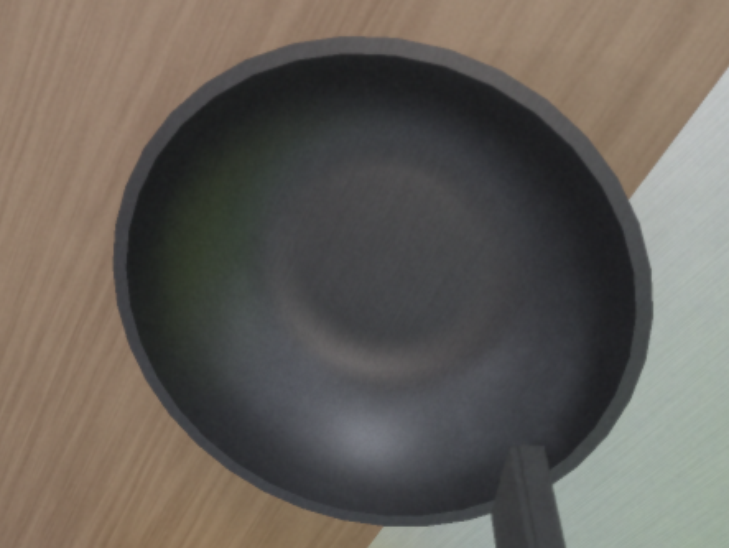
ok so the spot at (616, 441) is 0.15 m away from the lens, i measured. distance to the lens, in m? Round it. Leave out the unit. 0.15
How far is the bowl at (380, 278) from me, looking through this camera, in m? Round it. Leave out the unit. 0.14
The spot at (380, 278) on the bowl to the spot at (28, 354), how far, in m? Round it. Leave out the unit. 0.08
